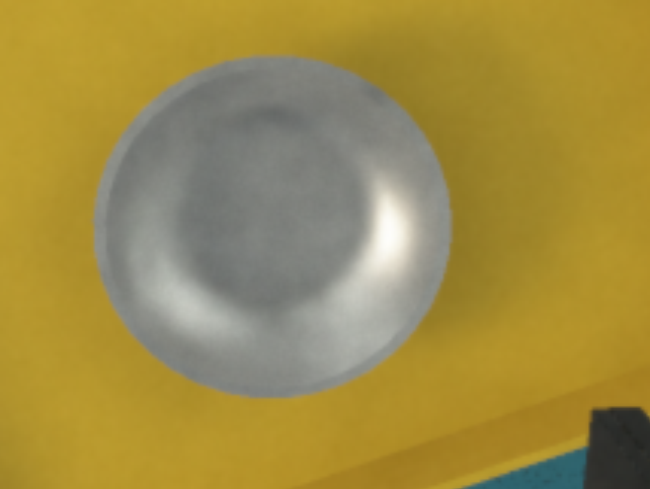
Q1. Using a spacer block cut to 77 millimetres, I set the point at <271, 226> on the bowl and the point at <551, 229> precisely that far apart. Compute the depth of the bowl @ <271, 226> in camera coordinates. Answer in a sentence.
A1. The camera is 235 millimetres from the bowl @ <271, 226>.

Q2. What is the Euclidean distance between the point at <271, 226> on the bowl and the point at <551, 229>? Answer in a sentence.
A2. I'll go with the given 77 millimetres.

